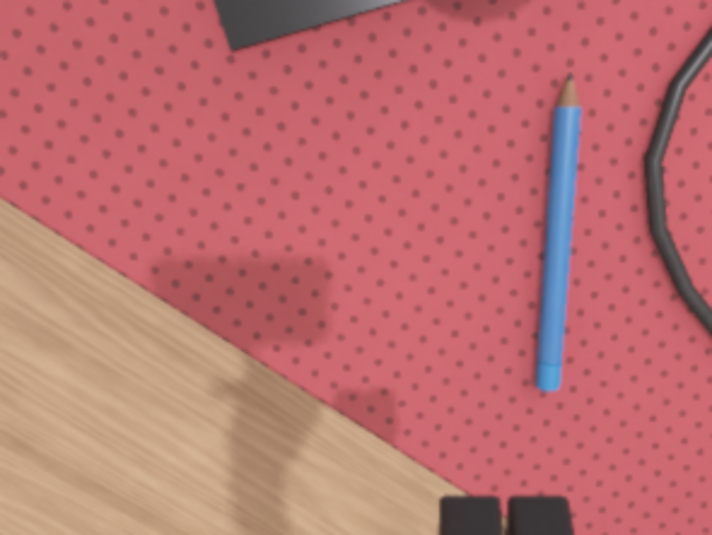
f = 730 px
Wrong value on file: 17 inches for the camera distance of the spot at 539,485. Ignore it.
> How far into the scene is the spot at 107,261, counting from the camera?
11.1 inches
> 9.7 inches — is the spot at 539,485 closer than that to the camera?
no
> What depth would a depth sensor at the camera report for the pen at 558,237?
10.3 inches
